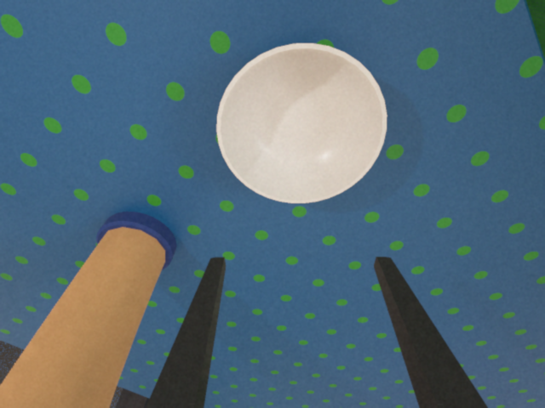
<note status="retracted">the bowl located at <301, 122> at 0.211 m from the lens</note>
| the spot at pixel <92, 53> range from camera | 0.241 m. |
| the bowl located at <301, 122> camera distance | 0.265 m. |
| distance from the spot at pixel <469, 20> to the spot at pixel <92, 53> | 0.293 m. |
